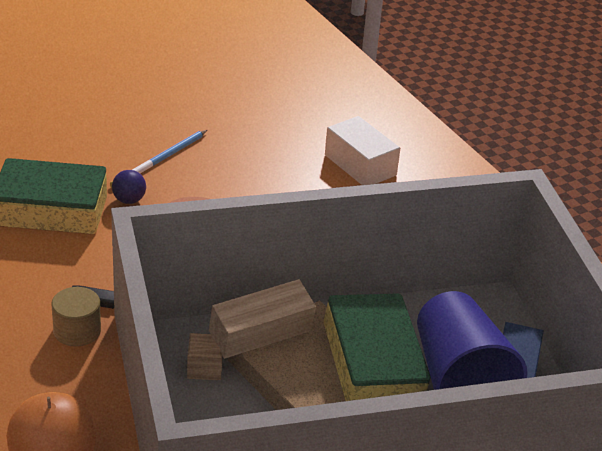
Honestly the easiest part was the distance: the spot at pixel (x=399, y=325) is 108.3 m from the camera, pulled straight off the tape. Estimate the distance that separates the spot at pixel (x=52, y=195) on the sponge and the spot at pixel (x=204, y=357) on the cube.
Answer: about 25.2 centimeters
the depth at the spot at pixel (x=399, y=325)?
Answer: Roughly 108.3 centimeters. The 108.3 m figure must have the wrong number or unit.
